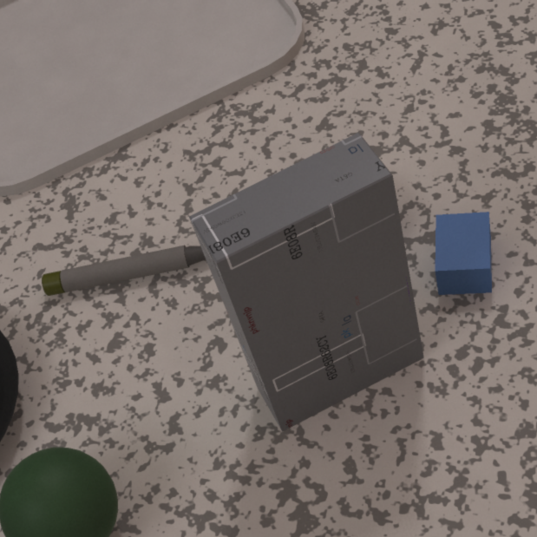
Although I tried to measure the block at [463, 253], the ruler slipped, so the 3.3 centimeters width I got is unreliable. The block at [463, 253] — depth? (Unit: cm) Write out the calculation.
True span ~ 3.3 cm
Opposite edges: (436, 254), (490, 252)
Apparent span = sqrt((490 - 436)**2 + (254 - 252)**2) = 54 px
Focal length ~ 1140 px
Depth = focal length * true span / apparent span = 1140 * 3.3 / 54 = 69.7 cm
